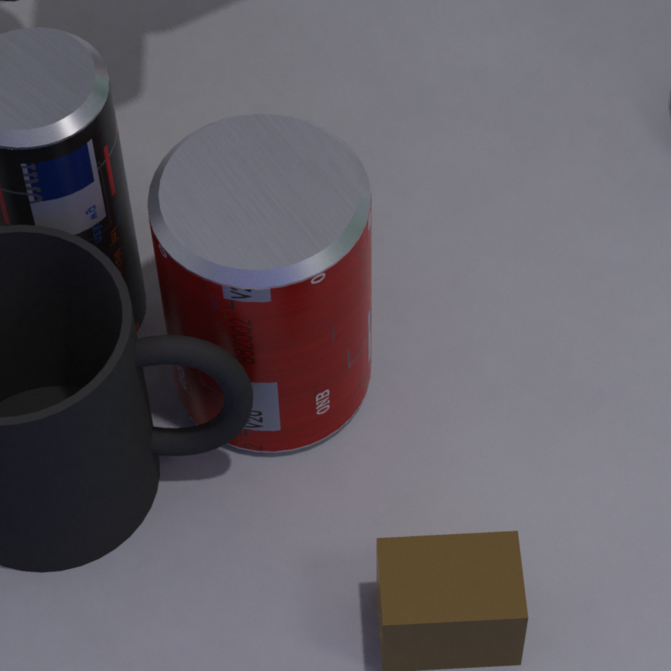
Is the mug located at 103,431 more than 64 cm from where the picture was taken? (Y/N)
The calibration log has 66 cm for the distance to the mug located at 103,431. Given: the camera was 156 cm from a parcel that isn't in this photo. Y.
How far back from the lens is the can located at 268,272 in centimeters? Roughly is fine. 65 cm.
